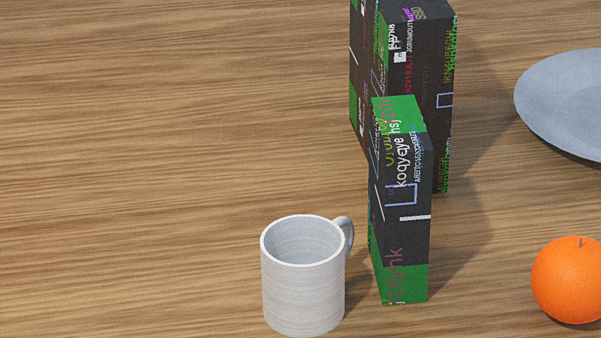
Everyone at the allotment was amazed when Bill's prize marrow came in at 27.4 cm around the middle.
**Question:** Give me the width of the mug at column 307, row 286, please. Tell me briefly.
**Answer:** The mug at column 307, row 286 has a width of 7 cm.

